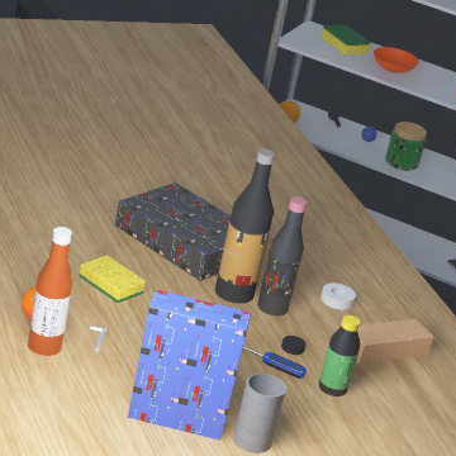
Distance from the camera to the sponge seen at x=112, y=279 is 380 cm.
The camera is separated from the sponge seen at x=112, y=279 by 380 cm.
